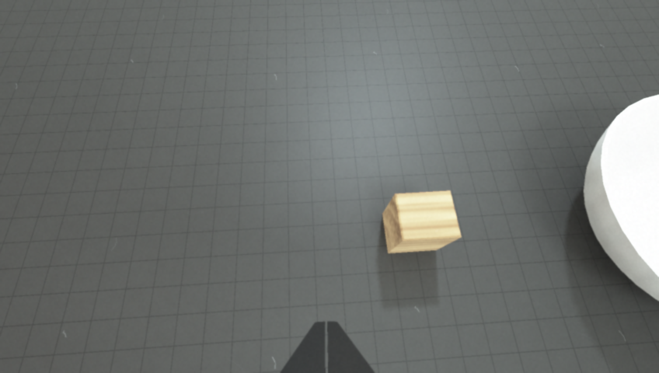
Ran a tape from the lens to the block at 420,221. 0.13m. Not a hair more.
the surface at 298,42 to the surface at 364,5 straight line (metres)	0.06
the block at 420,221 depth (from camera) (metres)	0.13
